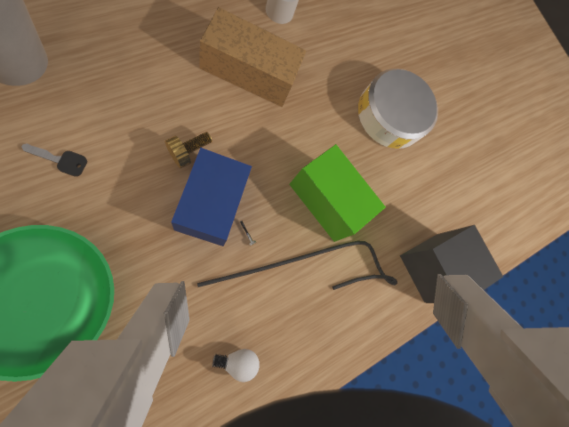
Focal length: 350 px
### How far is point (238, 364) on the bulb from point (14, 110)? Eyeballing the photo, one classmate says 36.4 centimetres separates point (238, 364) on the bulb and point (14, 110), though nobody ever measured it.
Around 30.2 centimetres.

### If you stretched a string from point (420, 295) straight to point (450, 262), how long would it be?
Around 6.4 centimetres.

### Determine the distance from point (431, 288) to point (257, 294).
Around 17.4 centimetres.

